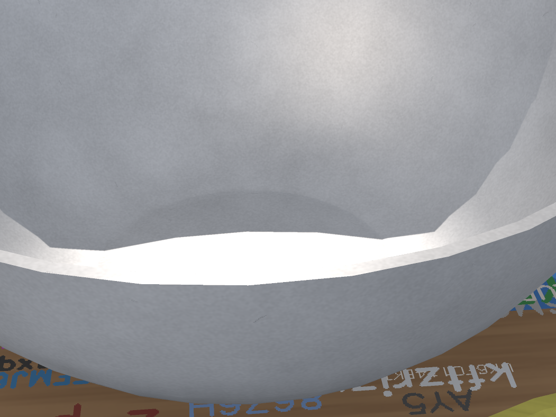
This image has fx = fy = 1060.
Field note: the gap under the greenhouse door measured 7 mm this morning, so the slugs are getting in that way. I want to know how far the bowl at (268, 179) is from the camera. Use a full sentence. Measured from the camera, the bowl at (268, 179) is 319 mm away.
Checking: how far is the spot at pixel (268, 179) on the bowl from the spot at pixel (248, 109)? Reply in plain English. Straight-line distance, the spot at pixel (268, 179) on the bowl to the spot at pixel (248, 109): 26 mm.
